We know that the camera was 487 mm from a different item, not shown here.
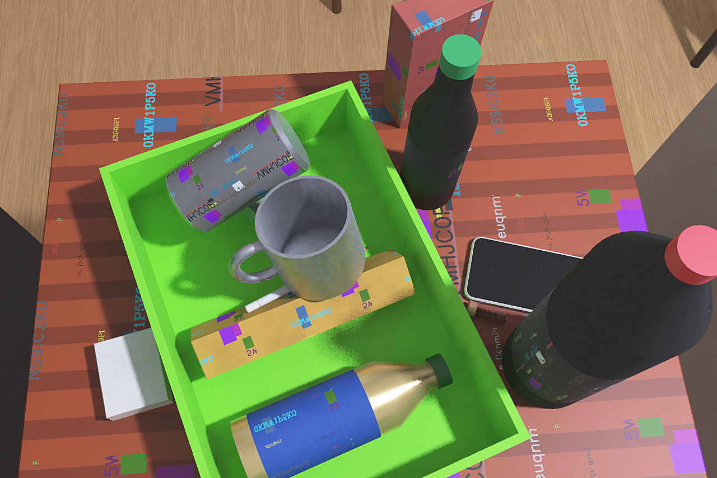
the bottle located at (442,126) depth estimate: 581 mm.
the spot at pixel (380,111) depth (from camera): 768 mm.
